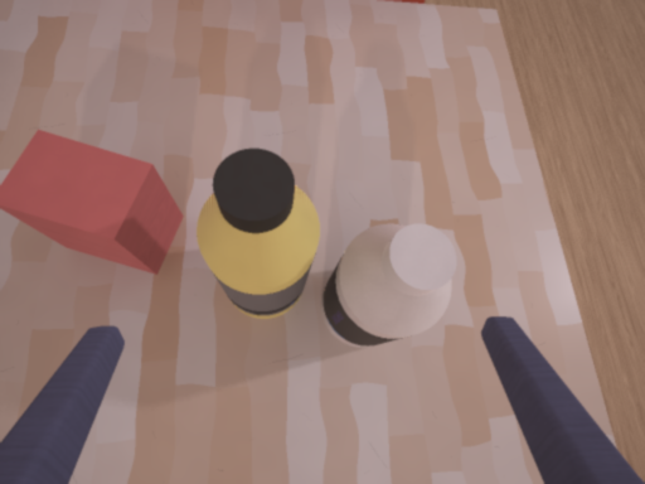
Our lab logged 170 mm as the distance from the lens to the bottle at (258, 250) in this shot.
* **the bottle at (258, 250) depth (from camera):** 170 mm
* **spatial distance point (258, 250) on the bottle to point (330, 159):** 201 mm
